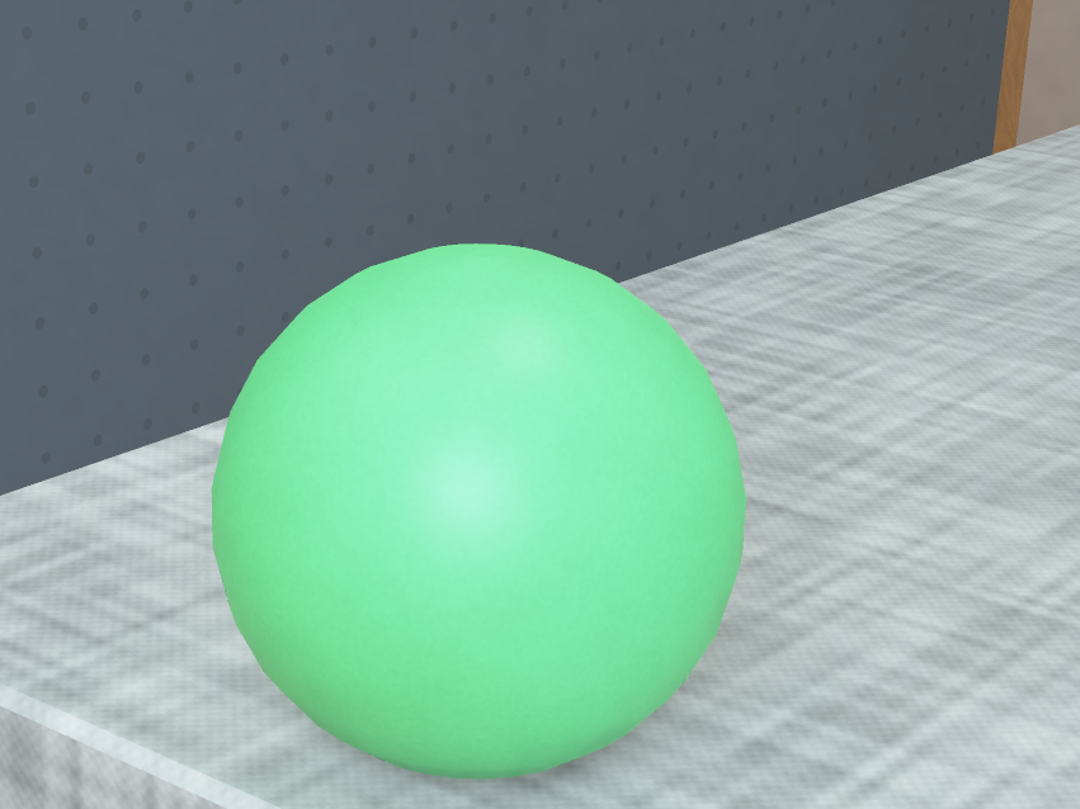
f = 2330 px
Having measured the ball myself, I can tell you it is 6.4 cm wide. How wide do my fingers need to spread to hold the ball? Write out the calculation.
Actual size = 6.4 cm, as given
There's nothing to calculate: the width is 6.4 cm.
